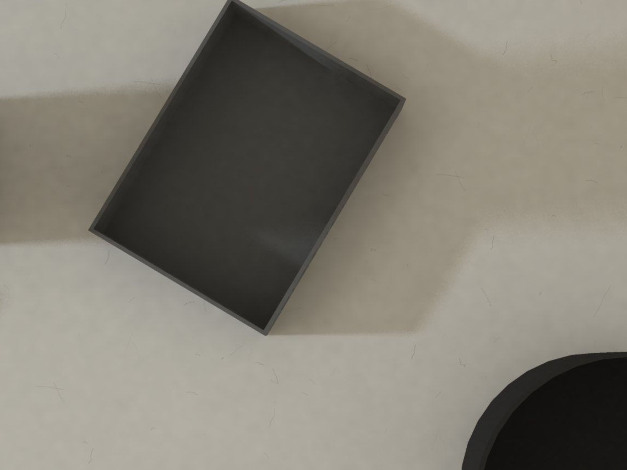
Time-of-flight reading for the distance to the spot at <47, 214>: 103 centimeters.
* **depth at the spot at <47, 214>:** 103 centimeters.
